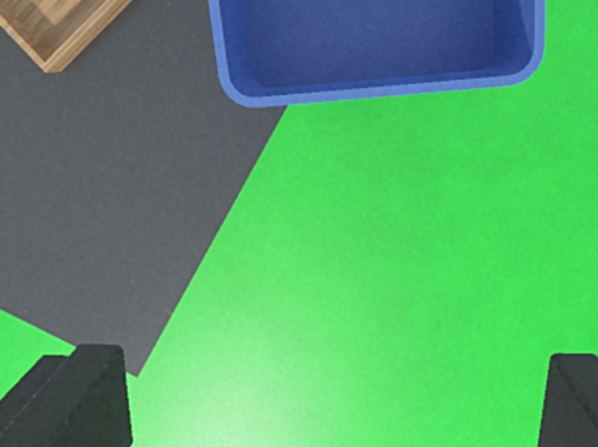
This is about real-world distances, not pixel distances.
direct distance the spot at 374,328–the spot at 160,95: 22.8 cm.
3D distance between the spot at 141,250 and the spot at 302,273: 12 cm.
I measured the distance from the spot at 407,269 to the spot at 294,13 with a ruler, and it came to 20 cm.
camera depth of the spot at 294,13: 38.8 cm.
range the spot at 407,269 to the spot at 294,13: 20 cm.
